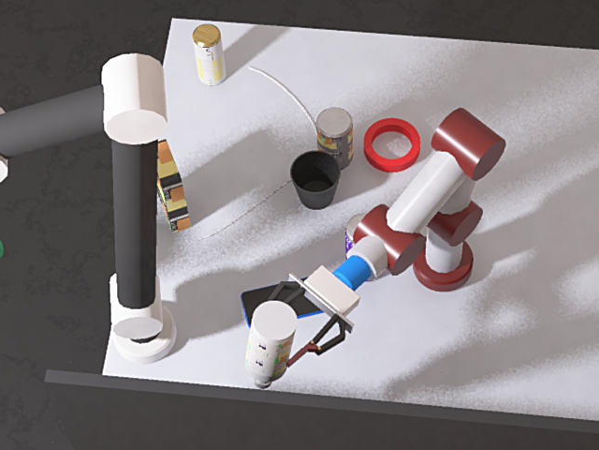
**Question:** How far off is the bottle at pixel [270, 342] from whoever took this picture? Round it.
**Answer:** About 2.3m.

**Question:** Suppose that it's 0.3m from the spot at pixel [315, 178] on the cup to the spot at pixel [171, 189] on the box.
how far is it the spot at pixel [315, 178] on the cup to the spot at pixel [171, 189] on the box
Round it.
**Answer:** 0.3m.

